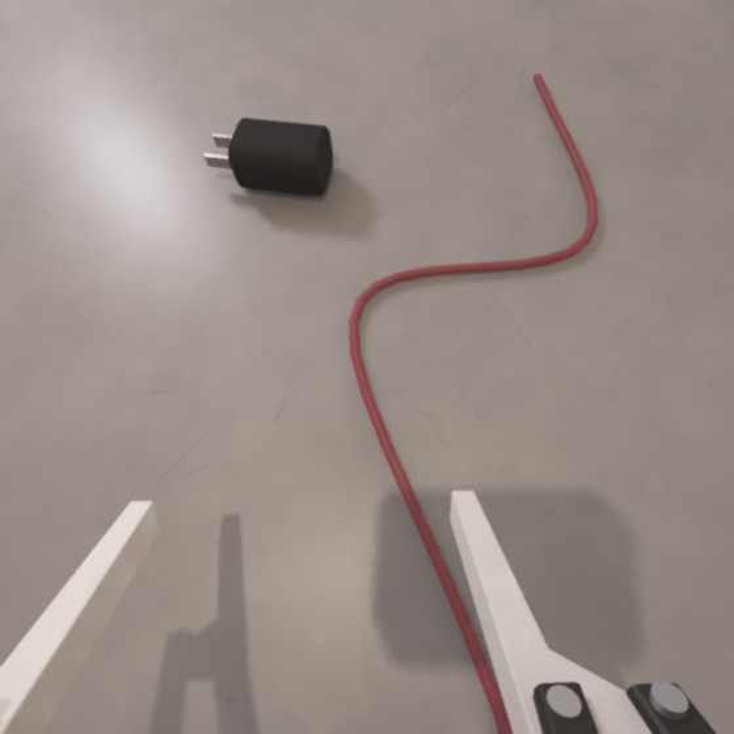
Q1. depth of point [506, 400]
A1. 18.4 centimetres

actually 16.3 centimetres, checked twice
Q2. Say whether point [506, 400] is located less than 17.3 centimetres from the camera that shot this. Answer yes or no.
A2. yes

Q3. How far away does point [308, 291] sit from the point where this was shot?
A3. 18.4 centimetres

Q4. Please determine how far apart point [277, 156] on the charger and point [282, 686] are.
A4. 17.9 centimetres

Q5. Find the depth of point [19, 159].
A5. 22.1 centimetres

